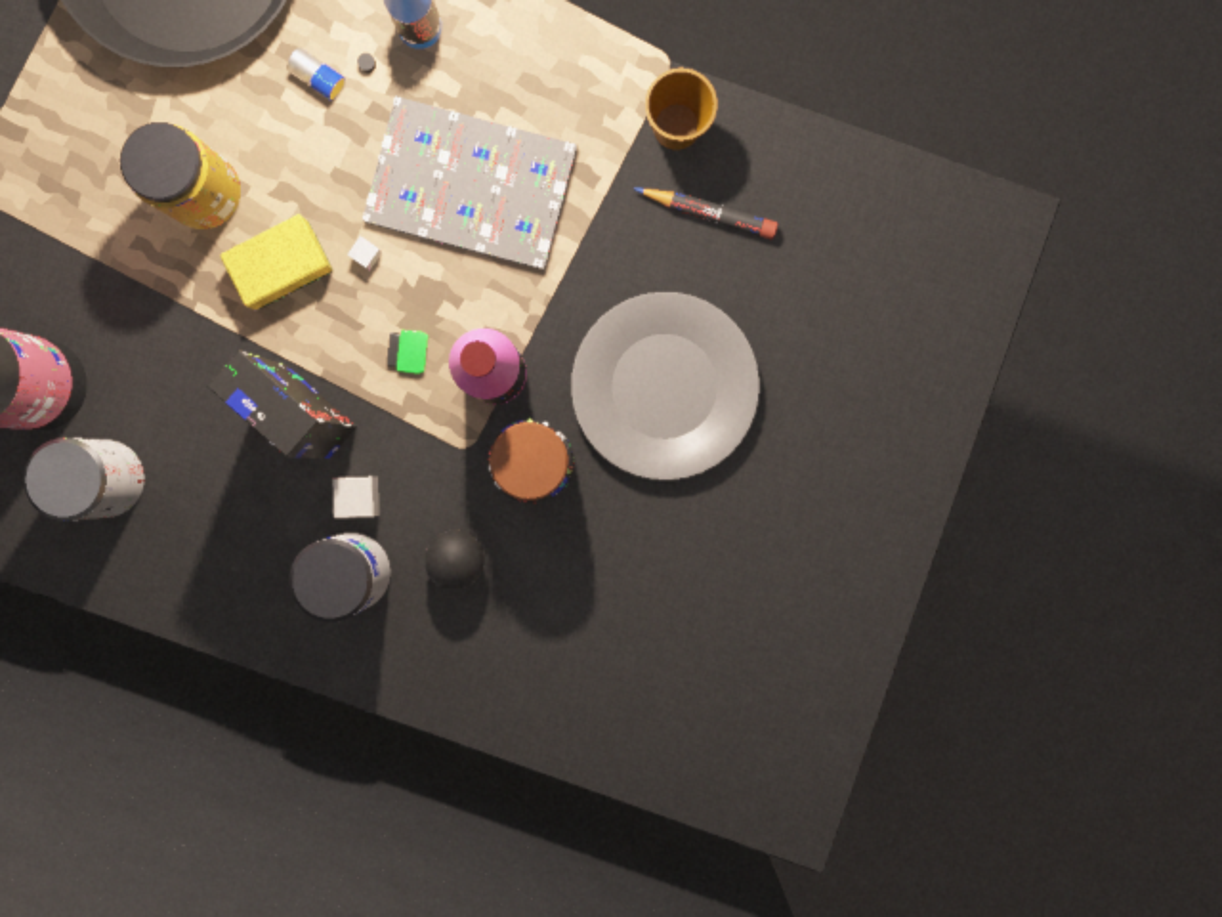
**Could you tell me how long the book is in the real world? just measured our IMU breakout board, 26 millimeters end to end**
181 millimeters or so.

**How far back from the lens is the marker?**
The marker sits about 1352 millimeters away.

